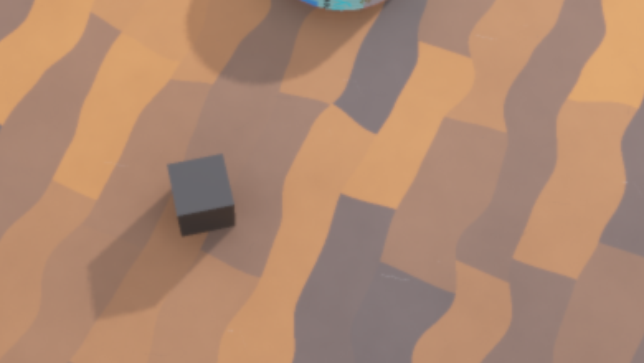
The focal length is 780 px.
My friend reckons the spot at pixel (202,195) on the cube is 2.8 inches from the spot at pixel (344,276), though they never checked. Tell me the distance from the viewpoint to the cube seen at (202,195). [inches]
approx. 14.3 inches
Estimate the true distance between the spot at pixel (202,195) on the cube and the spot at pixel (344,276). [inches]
approx. 3.1 inches
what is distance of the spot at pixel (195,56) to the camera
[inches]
approx. 16.8 inches
